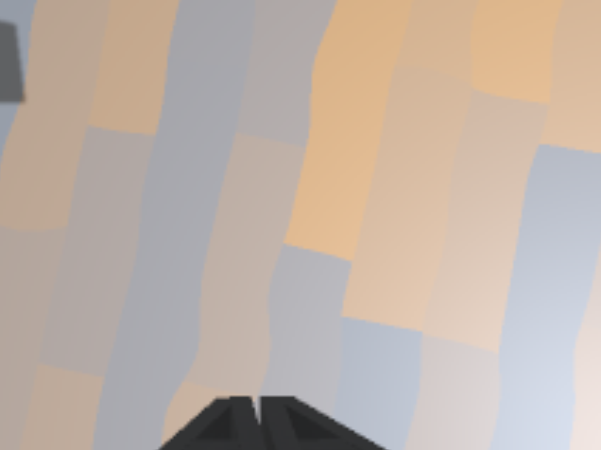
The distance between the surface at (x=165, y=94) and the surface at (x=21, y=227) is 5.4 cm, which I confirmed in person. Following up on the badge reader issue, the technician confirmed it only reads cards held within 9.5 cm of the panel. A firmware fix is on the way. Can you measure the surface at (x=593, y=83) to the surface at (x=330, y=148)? 7.1 cm.
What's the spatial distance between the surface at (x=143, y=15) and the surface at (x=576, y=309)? 13.9 cm.
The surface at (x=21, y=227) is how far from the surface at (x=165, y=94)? 5.4 cm.
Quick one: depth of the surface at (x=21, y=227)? 27.6 cm.
